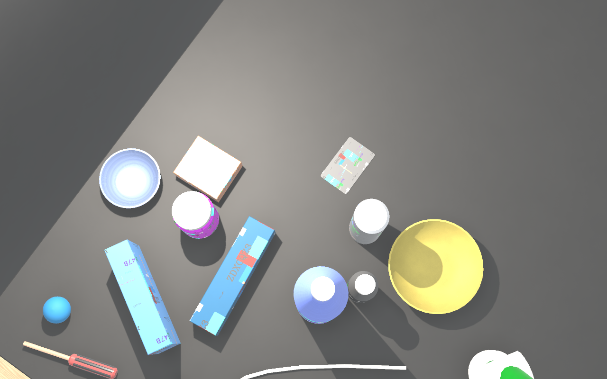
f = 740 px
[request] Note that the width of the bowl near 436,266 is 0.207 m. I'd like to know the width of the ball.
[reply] 0.057 m.
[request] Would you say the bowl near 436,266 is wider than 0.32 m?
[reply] No.
